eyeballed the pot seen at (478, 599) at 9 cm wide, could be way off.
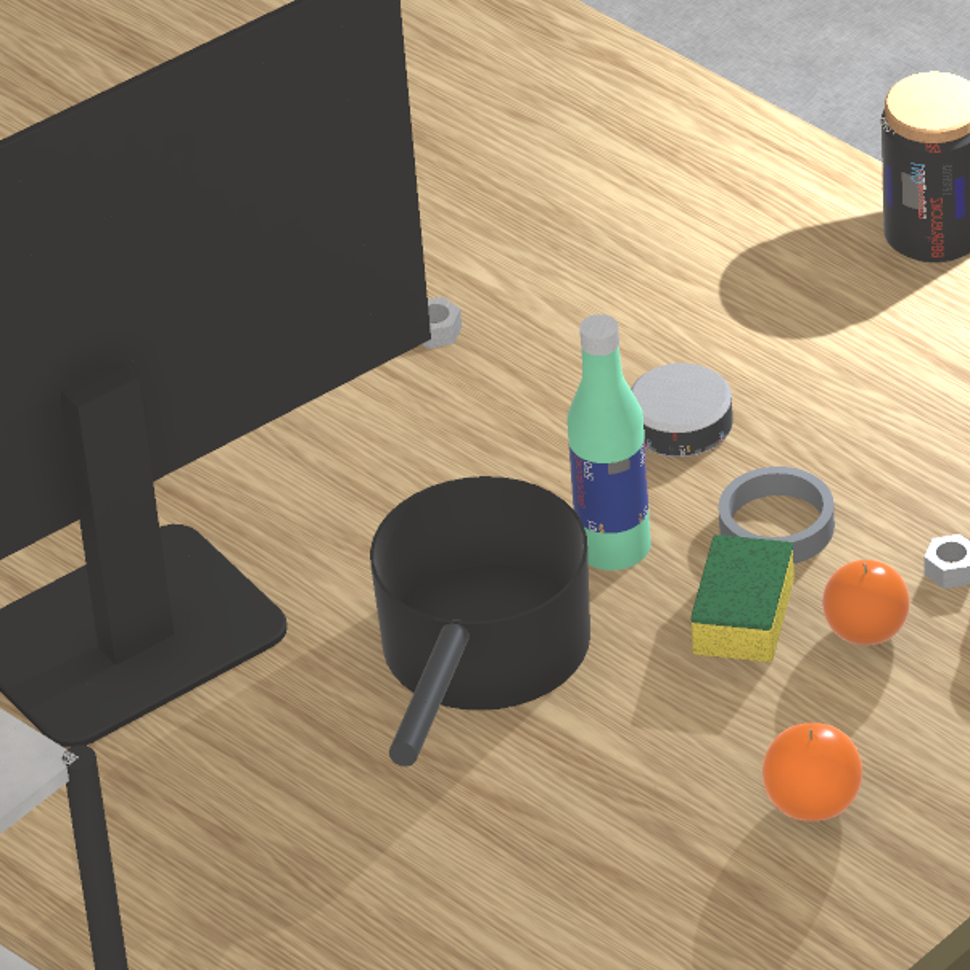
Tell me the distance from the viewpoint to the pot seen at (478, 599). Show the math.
True span ≈ 16.4 cm
Edges: (380, 627), (589, 606)
Span in the image = √((589 - 380)² + (627 - 606)²) = 210 px
Focal length ≈ 5900 px
Distance from the camera = focal length × true span / span in the image = 5900 × 16.4 / 210 = 460.8 cm
